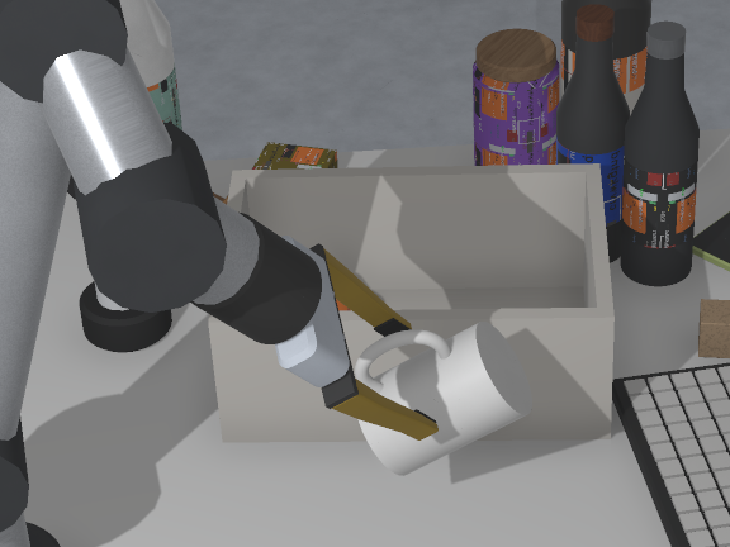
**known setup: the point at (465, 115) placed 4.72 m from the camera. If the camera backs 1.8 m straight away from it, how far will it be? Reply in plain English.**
It works out to 6.52 m.

